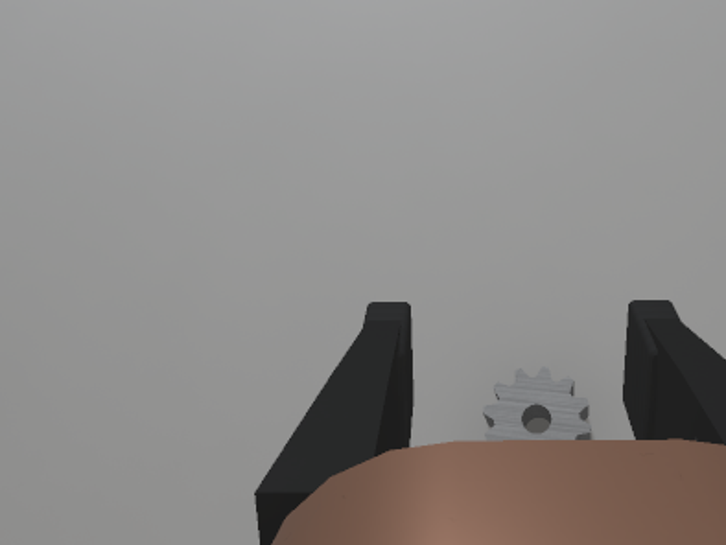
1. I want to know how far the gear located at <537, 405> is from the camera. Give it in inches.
9.8 inches
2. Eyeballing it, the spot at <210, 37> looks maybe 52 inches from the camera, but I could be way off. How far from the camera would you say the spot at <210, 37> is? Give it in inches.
13.3 inches
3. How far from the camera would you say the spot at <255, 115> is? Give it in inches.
12.7 inches
